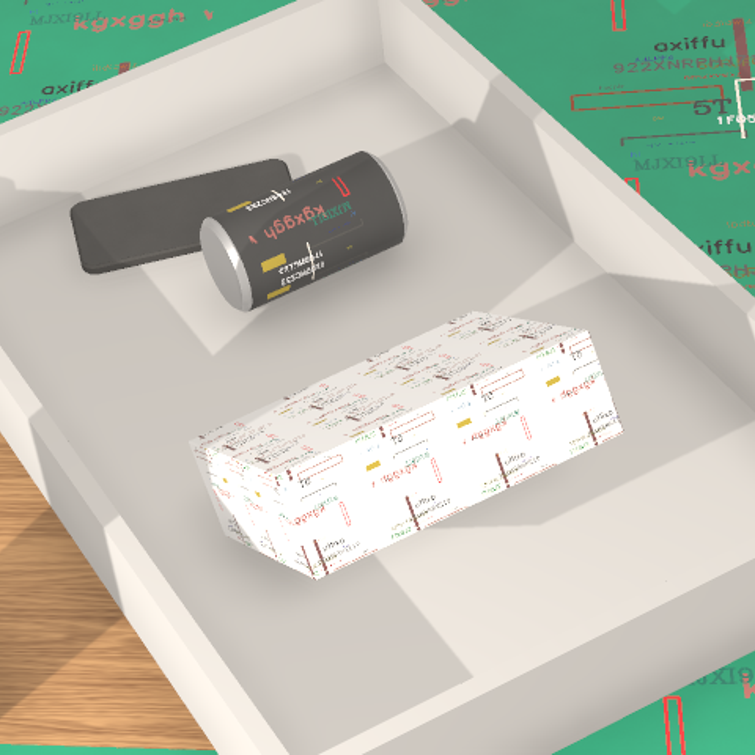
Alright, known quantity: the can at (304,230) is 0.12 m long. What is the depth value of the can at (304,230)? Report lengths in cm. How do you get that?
Real span = 12.0 cm (as stated)
Endpoints: (211, 271), (398, 189)
Span in pixels = sqrt((398 - 211)^2 + (271 - 189)^2) = 204 px
Focal length: about 2480 px
Depth = focal length * real span / span in pixels = 2480 * 12.0 / 204 = 145.9 cm
